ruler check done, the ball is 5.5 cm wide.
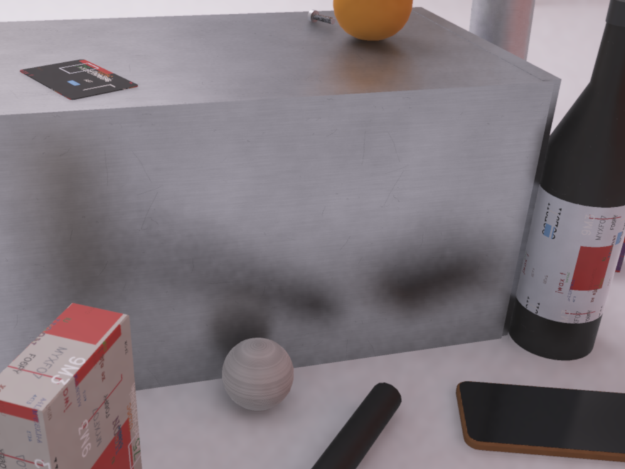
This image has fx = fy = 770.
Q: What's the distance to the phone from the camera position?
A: 59.6 cm
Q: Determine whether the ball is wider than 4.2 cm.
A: yes
